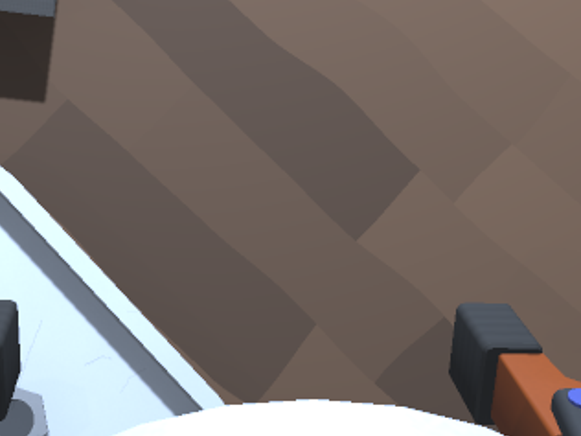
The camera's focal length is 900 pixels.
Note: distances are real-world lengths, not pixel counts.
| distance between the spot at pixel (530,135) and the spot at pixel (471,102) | 21 mm |
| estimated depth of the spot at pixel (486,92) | 292 mm |
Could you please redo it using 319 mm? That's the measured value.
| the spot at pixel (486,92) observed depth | 319 mm |
